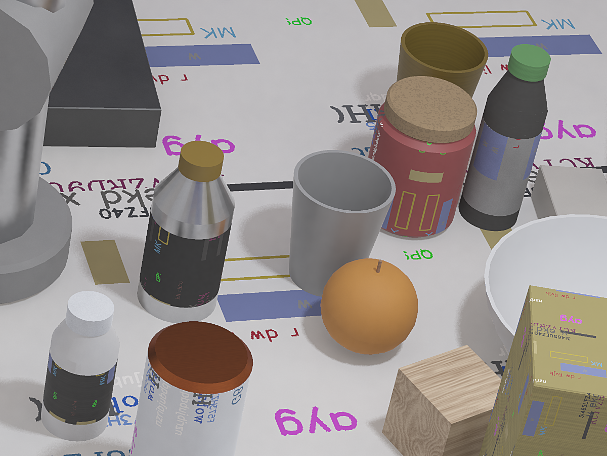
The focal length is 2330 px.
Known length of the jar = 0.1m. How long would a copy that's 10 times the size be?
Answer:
1m
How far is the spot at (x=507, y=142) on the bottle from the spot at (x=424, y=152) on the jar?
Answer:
0.06m
